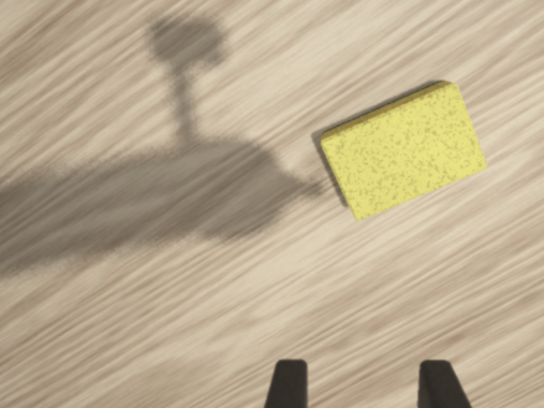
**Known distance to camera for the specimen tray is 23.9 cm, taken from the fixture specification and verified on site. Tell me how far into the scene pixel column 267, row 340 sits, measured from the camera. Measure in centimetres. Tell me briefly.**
The camera is 40.6 cm from pixel column 267, row 340.

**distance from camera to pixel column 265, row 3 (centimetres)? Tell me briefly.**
About 31.4 cm from the camera.

